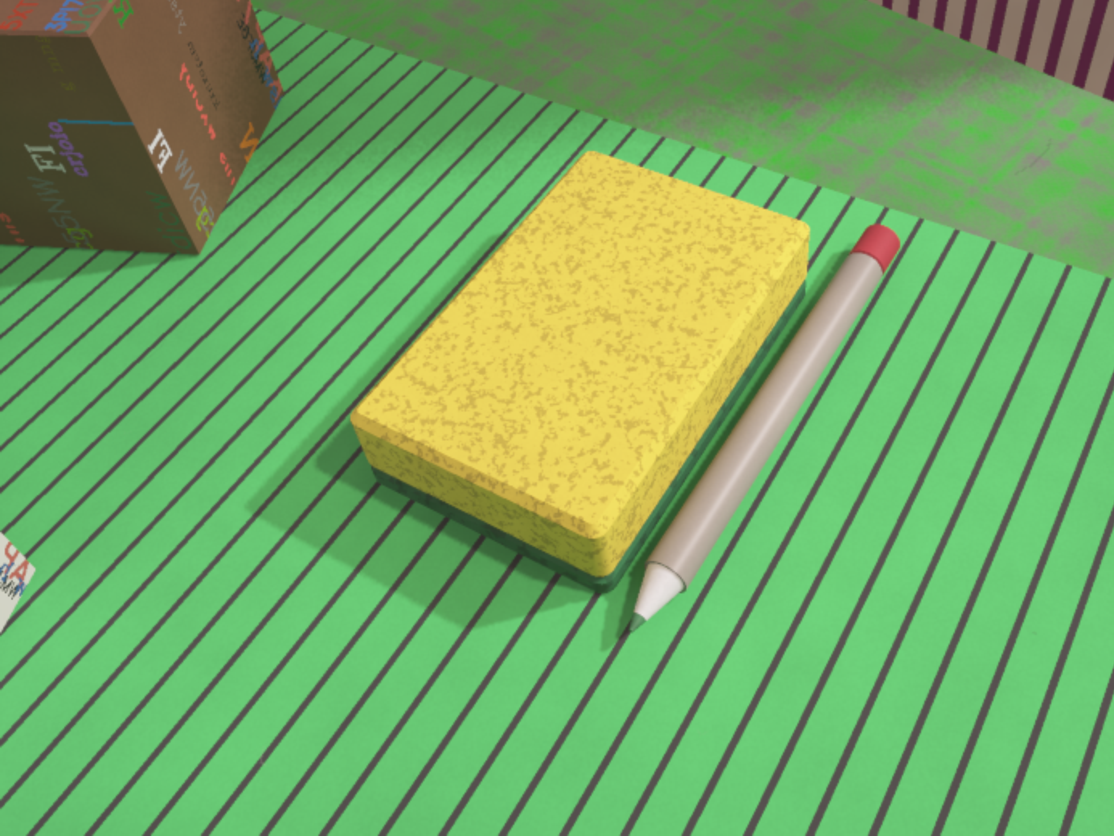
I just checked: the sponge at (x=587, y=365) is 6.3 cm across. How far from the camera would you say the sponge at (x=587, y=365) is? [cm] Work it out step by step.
True size = 6.3 cm (from the question)
Opposite edges: (474, 276), (714, 432)
Size in pixels = sqrt((714 - 474)^2 + (432 - 276)^2) = 286 px
Focal length: about 1150 px
Depth = focal length * true size / size in pixels = 1150 * 6.3 / 286 = 25.3 cm
